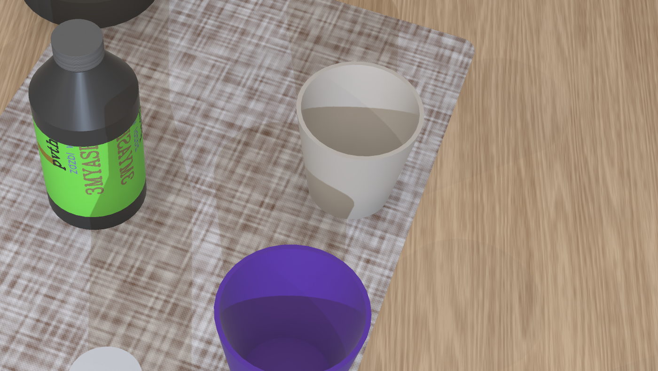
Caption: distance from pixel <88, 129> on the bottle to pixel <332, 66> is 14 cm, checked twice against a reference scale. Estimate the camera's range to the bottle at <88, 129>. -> Seen from the camera, the bottle at <88, 129> lies at a depth of 58 cm.
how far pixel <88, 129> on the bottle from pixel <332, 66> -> Measured point to point, pixel <88, 129> on the bottle and pixel <332, 66> are 14 cm apart.
